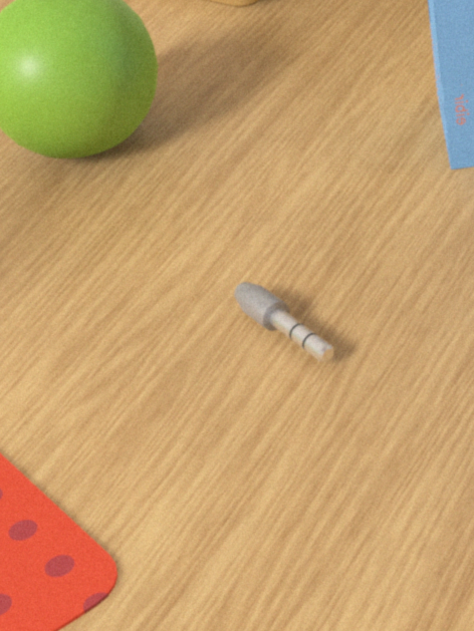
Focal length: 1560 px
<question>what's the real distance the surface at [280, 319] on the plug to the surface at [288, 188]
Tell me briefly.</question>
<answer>9.6 cm or so.</answer>
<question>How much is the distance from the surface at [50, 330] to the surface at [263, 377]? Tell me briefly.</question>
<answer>About 8.7 cm apart.</answer>
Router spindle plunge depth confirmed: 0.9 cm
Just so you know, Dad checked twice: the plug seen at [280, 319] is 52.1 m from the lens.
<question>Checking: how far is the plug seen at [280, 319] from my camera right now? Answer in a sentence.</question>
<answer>Roughly 52.1 cm. The 52.1 m figure must have the wrong number or unit.</answer>
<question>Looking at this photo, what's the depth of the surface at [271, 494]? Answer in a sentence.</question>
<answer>The surface at [271, 494] sits about 46.4 cm away.</answer>
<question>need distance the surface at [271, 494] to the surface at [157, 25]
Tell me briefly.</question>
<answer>About 33.8 cm.</answer>
